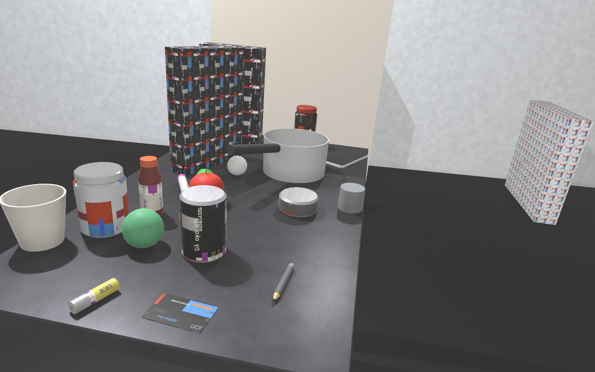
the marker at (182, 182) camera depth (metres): 0.91
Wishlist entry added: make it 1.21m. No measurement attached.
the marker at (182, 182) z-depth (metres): 0.91
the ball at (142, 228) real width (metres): 0.06
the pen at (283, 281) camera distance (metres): 0.61
